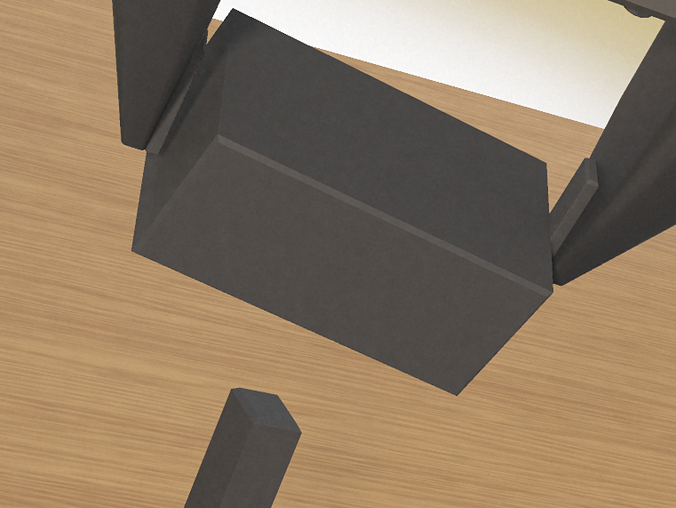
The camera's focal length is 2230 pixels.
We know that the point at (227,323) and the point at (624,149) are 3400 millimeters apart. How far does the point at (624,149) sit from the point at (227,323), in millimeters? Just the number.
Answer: 3400
